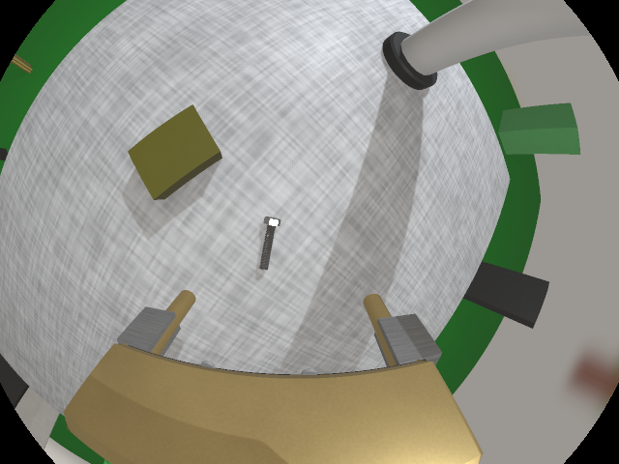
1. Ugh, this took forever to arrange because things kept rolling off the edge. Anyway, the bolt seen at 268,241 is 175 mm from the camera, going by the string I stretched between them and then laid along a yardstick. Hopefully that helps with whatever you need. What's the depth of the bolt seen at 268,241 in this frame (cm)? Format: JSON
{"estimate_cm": 17.5}
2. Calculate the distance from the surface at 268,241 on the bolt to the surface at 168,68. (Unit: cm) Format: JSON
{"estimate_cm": 19}
